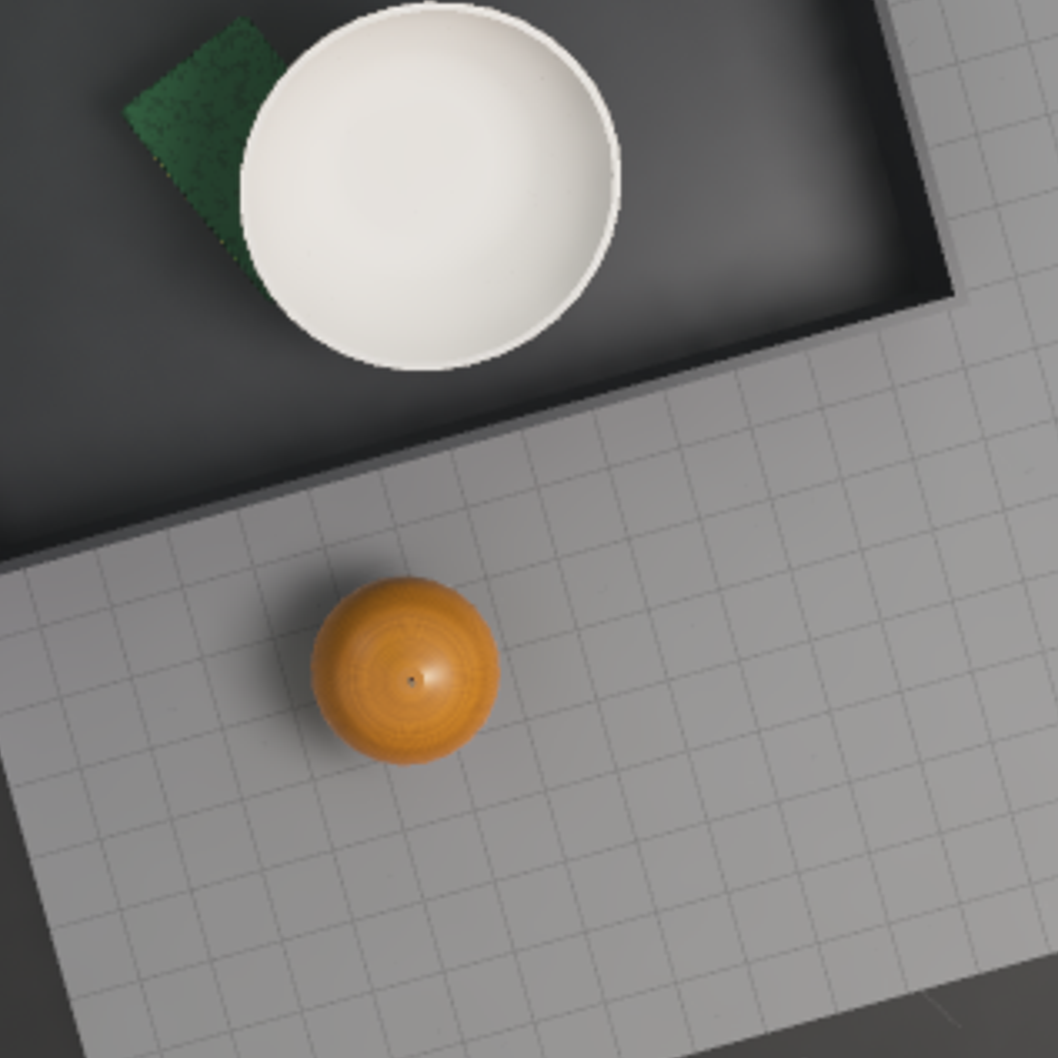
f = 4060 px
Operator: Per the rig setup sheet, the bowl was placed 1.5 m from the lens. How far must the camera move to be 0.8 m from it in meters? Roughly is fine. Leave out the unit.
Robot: 0.7
